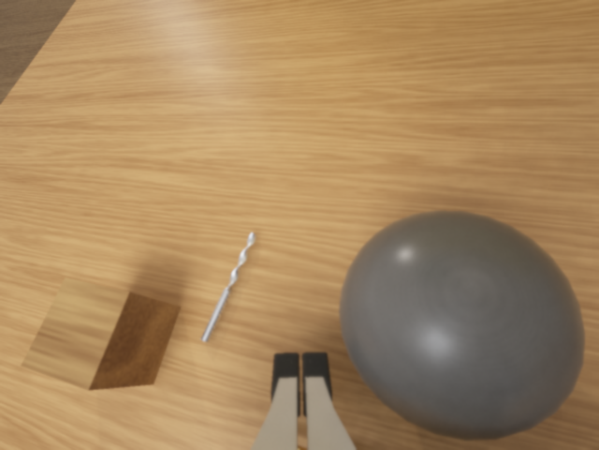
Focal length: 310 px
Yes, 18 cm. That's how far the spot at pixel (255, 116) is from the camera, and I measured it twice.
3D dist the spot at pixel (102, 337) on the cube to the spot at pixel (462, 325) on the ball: 11.3 cm
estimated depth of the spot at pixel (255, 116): 18 cm
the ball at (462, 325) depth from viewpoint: 6 cm
